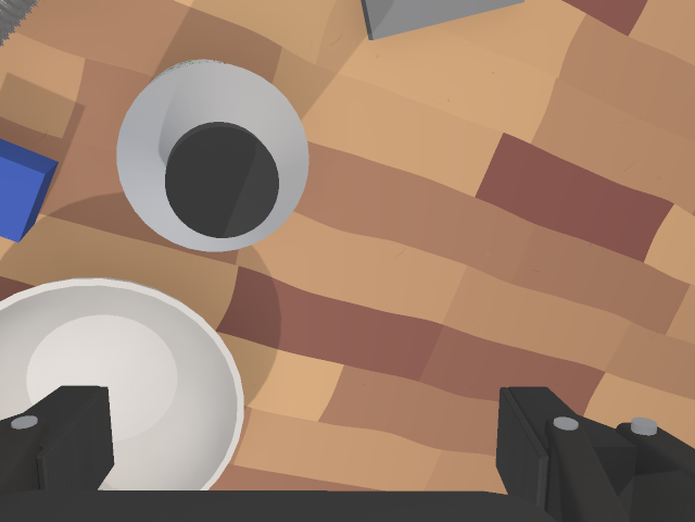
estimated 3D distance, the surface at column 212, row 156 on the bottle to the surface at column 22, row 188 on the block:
118 millimeters
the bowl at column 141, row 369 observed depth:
307 millimeters
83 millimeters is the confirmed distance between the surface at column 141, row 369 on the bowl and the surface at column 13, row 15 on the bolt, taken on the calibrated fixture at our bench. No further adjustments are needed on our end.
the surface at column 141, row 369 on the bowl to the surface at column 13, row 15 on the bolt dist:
83 millimeters
